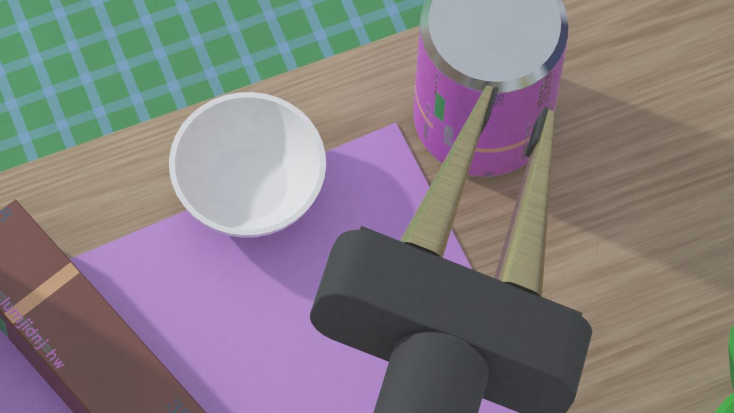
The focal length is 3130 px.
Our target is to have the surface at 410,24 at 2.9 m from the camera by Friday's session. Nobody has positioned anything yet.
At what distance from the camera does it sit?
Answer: approximately 2.59 m
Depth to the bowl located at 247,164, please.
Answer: approximately 1.63 m
